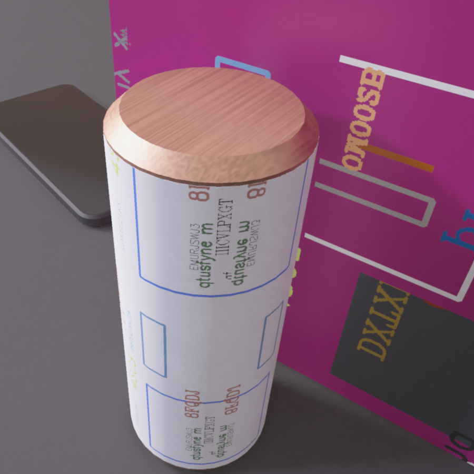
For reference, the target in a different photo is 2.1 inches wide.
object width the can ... 2 inches.
